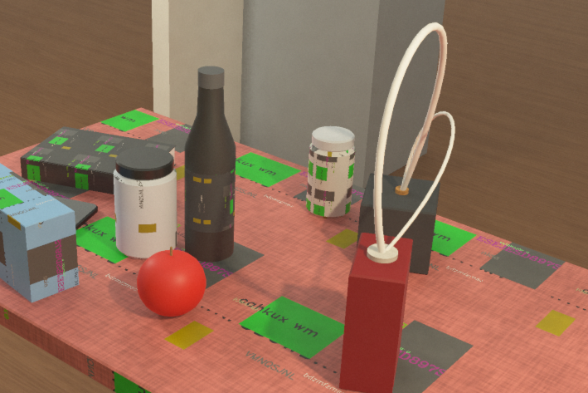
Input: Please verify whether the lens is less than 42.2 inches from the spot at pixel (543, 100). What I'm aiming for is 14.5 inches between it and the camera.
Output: no
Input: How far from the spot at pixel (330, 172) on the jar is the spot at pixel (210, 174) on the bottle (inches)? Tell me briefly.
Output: It comes to 7.7 inches.
